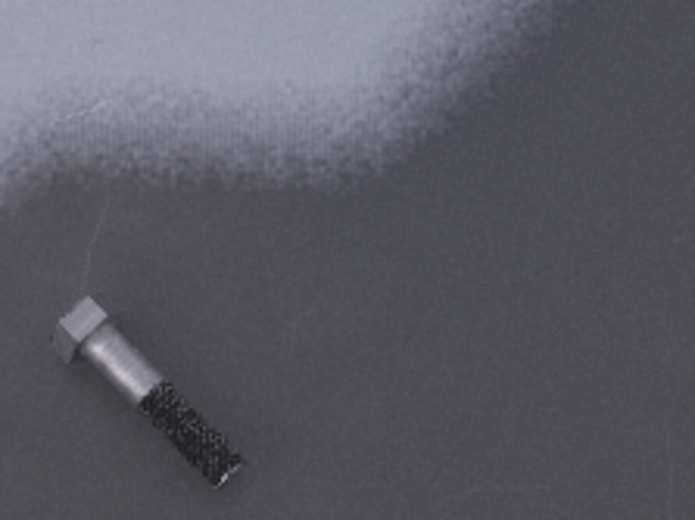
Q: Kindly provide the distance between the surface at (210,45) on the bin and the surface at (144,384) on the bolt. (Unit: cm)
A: roughly 3.6cm
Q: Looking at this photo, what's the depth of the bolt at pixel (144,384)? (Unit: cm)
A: roughly 15.7cm
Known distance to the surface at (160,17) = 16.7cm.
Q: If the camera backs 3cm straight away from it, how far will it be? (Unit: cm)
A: 19.7cm
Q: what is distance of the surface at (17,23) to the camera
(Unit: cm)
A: roughly 16.6cm
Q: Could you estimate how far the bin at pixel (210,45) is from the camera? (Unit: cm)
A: roughly 16.6cm
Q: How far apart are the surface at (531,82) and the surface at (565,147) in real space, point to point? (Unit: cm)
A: roughly 0.7cm
